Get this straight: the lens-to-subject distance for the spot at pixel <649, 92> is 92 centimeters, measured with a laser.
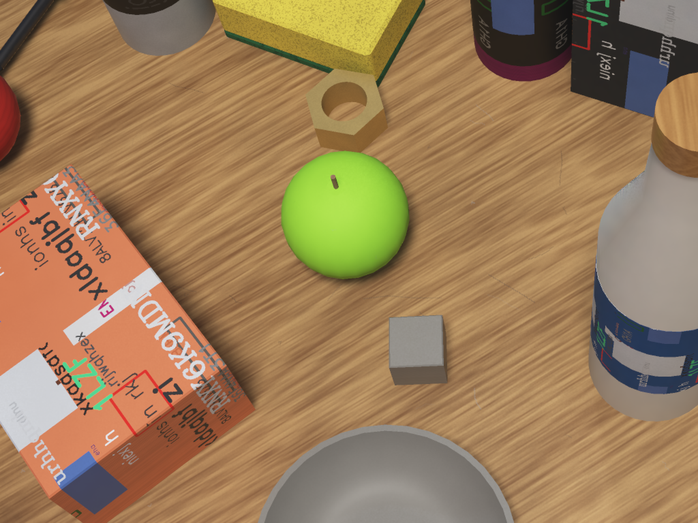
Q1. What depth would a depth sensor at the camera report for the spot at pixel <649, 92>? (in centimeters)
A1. 92

